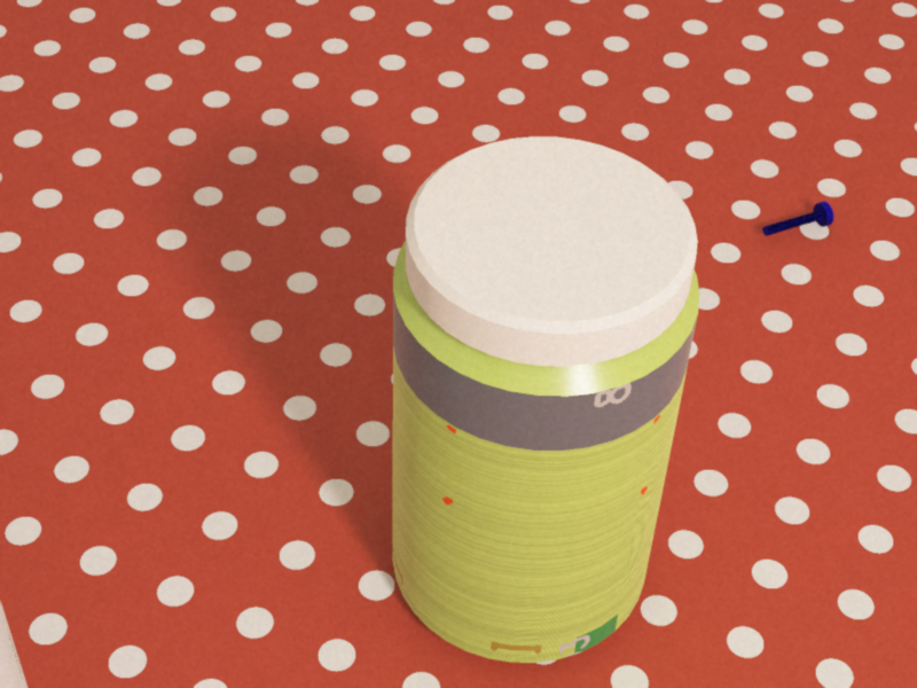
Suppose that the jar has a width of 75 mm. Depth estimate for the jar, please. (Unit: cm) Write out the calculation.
Real size = 7.5 cm (given)
Edges: (393, 399), (680, 399)
Size in pixels = 680 - 393 = 287 px
Focal length ~ 1560 px
Distance = focal length * real size / size in pixels = 1560 * 7.5 / 287 = 40.8 cm
